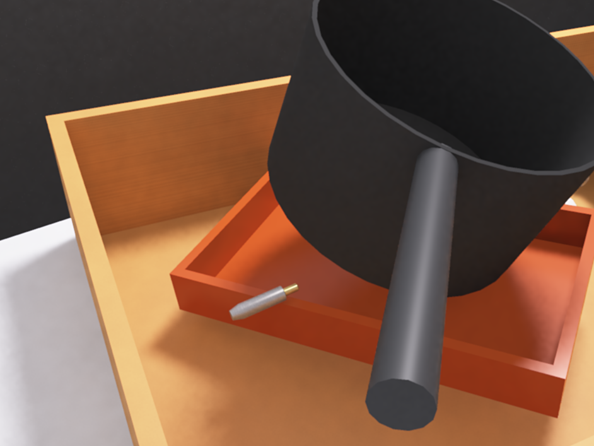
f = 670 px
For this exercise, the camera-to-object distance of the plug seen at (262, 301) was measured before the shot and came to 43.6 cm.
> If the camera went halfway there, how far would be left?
21.8 cm
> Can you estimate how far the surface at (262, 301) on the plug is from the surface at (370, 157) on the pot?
Approximately 13.2 cm
